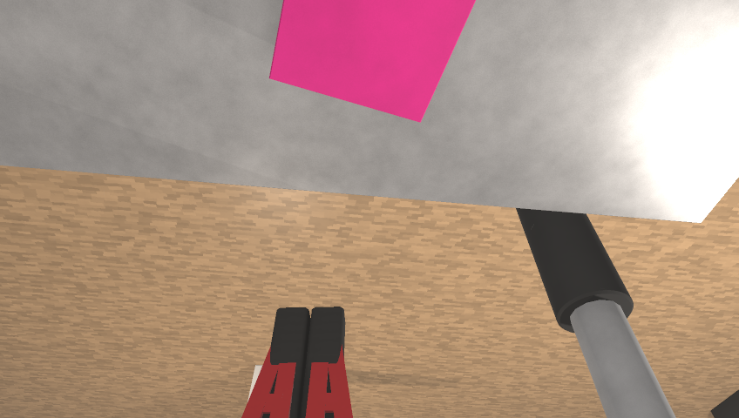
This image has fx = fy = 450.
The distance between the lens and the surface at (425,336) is 2.188 m.
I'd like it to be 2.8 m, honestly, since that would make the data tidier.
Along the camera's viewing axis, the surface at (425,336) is 2.188 m out.
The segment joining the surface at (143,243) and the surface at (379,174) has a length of 1.616 m.
